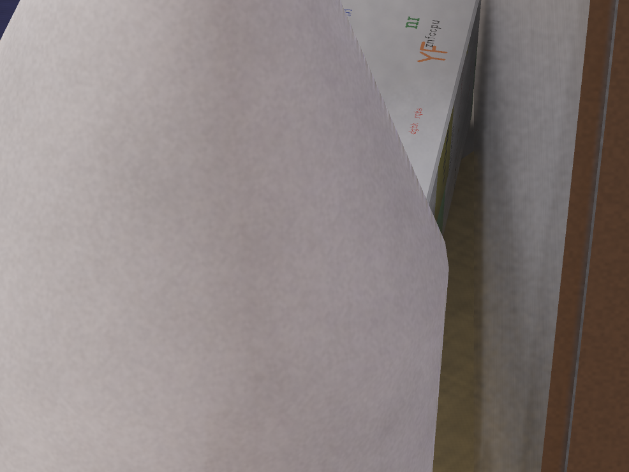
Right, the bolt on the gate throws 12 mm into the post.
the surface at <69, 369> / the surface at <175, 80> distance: 40 mm.
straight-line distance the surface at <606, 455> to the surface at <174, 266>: 92 mm.
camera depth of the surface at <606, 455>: 464 mm.
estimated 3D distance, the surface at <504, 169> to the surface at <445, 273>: 216 mm.
